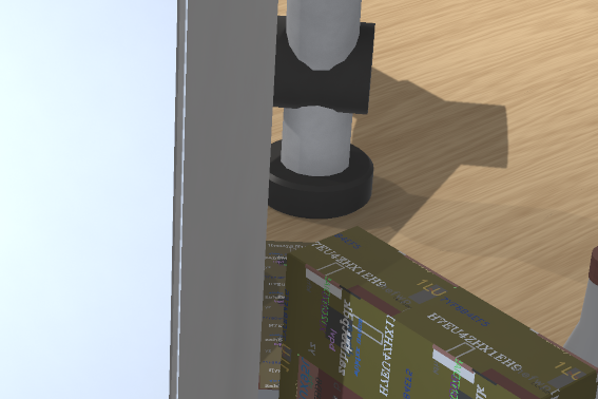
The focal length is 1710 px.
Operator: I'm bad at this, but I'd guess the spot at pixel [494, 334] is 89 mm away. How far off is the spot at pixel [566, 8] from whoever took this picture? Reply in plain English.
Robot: The depth of the spot at pixel [566, 8] is 2102 mm.
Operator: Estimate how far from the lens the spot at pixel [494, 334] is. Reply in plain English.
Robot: Along the camera's viewing axis, the spot at pixel [494, 334] is 949 mm out.
